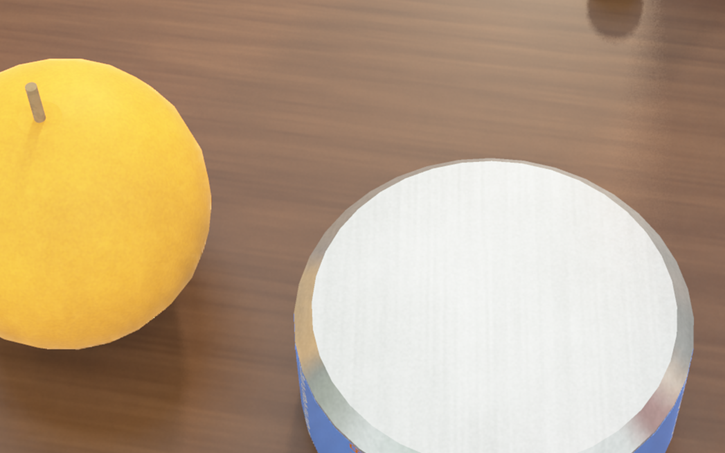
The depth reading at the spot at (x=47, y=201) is 13.6 in.
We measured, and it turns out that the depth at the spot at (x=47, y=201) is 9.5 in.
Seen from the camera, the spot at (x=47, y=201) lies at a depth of 9.5 in.
